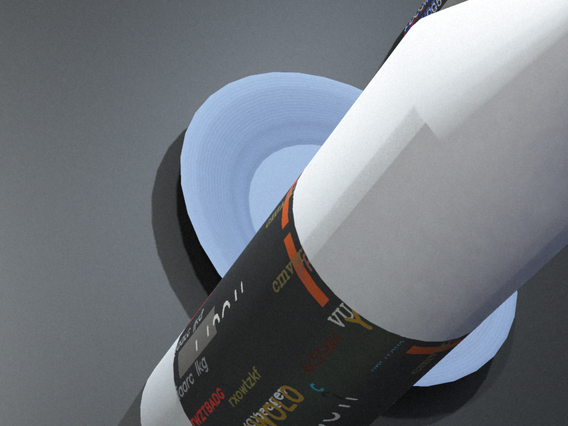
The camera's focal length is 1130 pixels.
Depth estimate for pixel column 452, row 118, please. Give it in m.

About 0.343 m.

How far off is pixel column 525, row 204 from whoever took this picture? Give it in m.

About 0.344 m.

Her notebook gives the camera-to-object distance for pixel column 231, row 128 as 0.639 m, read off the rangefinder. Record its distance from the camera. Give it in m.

0.639 m.

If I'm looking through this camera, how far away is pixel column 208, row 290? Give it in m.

About 0.576 m.

